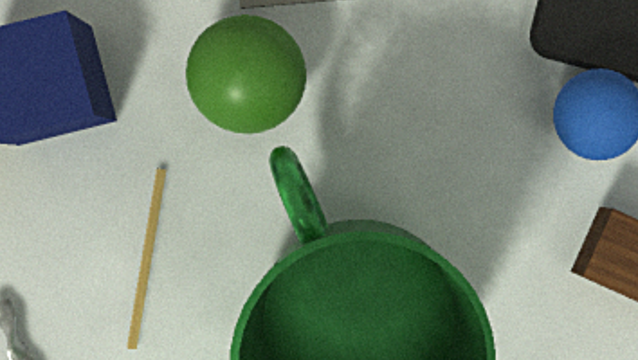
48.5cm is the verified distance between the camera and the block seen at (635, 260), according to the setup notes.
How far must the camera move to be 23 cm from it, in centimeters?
25.5 cm
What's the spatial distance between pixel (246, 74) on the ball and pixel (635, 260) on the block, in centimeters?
20.3 cm
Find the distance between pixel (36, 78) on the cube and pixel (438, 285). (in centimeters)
21 cm
